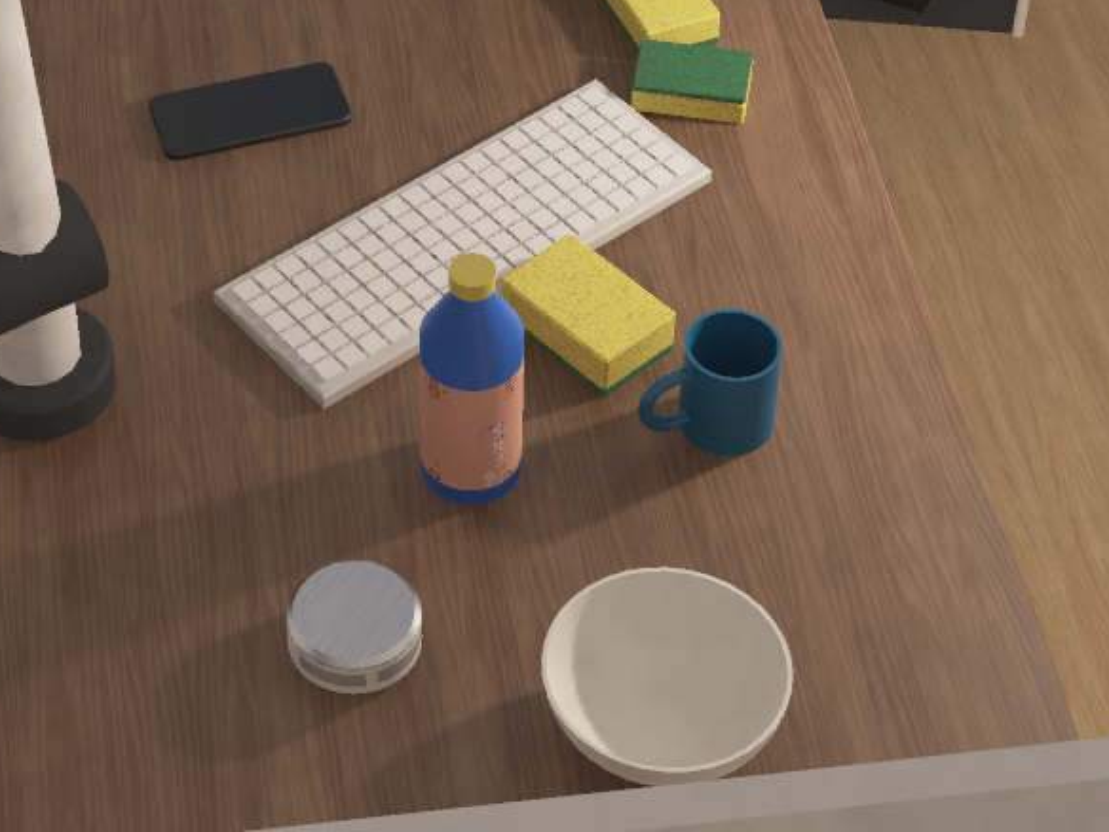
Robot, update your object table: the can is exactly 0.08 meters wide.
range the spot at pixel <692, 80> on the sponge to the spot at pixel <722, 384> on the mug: 0.34 meters
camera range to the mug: 1.86 meters
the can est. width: 0.08 meters
